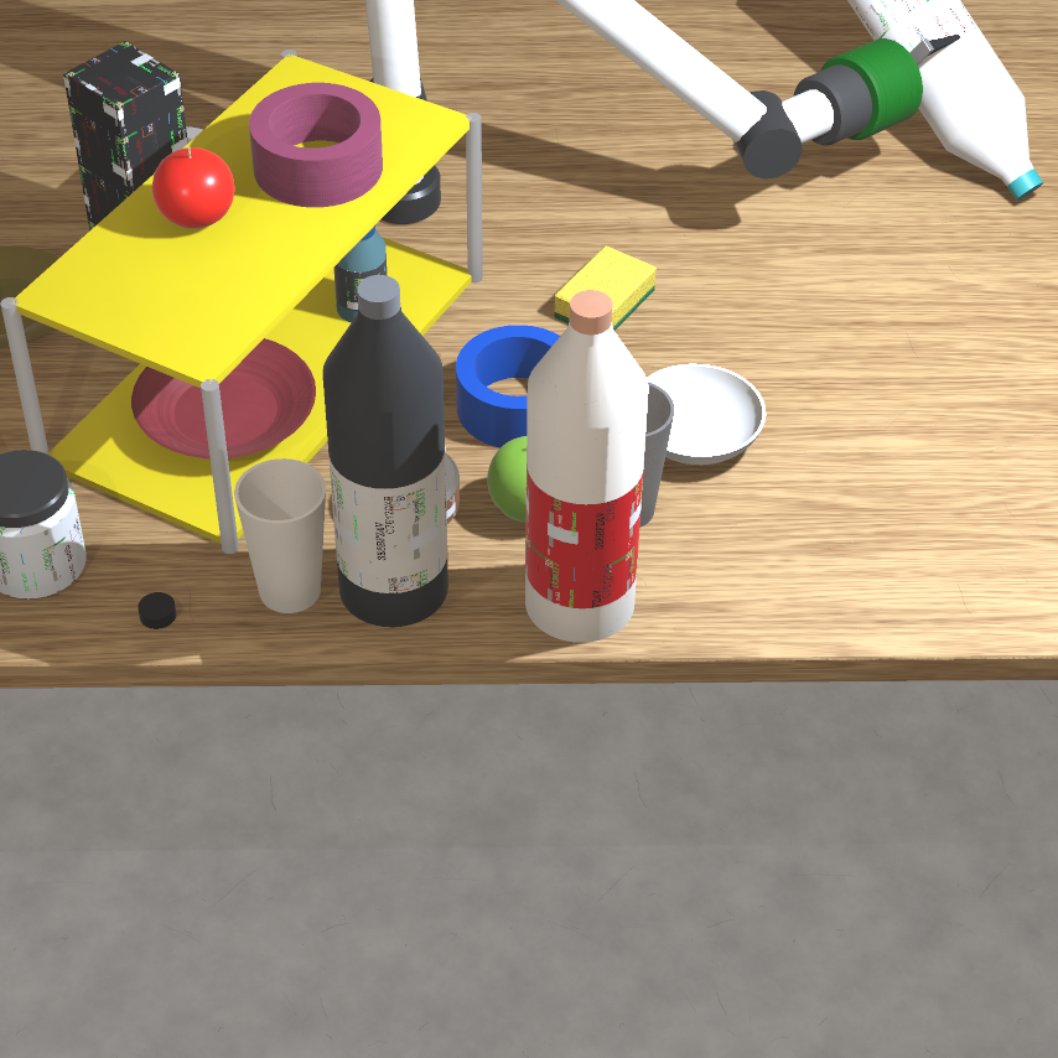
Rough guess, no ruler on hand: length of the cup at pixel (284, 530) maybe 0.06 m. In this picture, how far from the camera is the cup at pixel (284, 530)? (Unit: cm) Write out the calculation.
Physical size: about 12.4 cm
Endpoints: (279, 459), (279, 612)
Size in pixels = 612 - 459 = 153 px
Focal length: about 2230 px
Distance = focal length * physical size / size in pixels = 2230 * 12.4 / 153 = 180.7 cm
